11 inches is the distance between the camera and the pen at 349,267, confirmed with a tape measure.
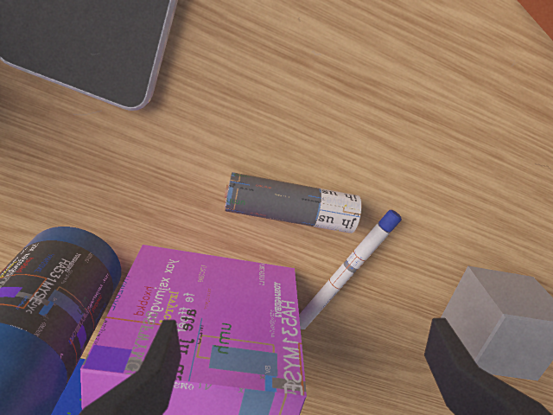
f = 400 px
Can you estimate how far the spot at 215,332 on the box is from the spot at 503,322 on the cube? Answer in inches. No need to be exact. roughly 7 inches
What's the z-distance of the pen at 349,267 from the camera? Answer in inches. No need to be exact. 11 inches
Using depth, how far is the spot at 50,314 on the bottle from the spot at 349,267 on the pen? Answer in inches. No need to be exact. roughly 7 inches
